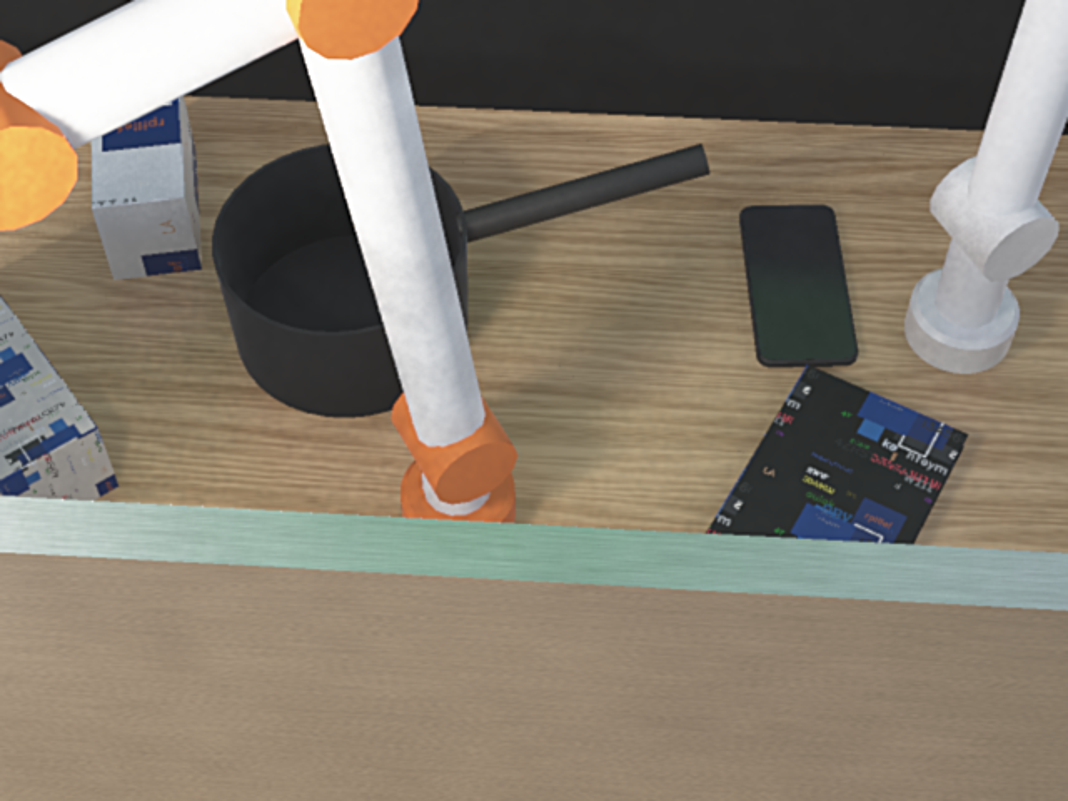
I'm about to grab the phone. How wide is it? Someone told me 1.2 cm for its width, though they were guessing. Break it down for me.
Distance from the camera ≈ 123.6 cm
Endpoints: (748, 292), (845, 279)
Span in the image = √((845 - 748)² + (292 - 279)²) = 98 px
Focal length ≈ 1730 px
Real span = distance from the camera · span in the image / focal length = 123.6 · 98 / 1730 = 7.0 cm
